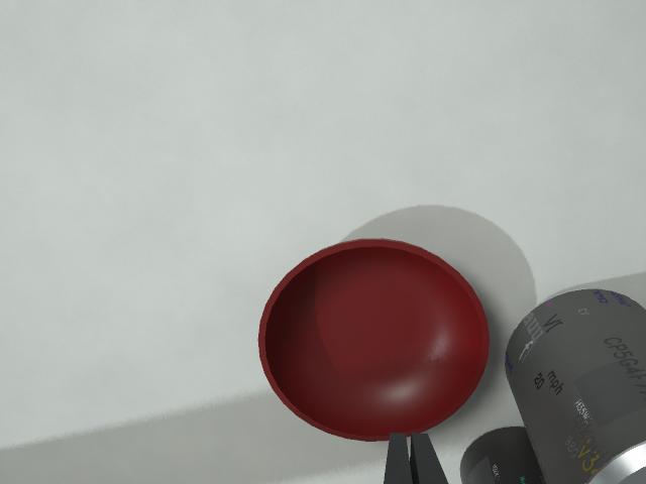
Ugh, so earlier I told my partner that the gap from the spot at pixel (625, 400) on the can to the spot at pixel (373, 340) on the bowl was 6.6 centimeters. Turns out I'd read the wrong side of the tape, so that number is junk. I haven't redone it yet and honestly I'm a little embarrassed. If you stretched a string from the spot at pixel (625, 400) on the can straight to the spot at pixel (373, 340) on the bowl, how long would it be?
12 centimeters
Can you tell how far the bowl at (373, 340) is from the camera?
29.1 centimeters
